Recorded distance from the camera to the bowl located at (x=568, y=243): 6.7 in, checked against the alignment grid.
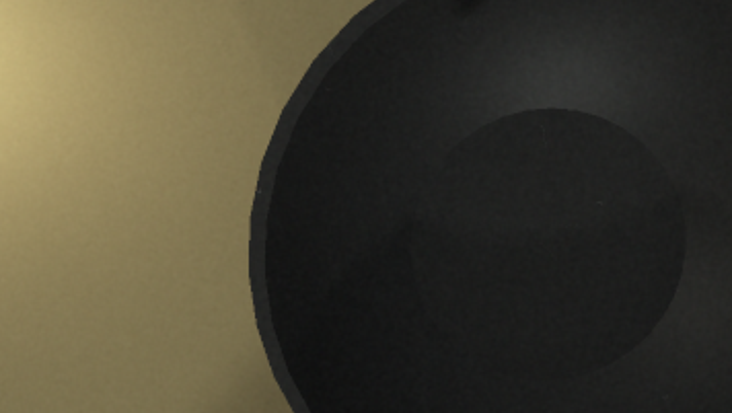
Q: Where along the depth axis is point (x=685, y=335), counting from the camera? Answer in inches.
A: 6.4 in from the camera.
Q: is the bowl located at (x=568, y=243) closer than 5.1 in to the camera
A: No
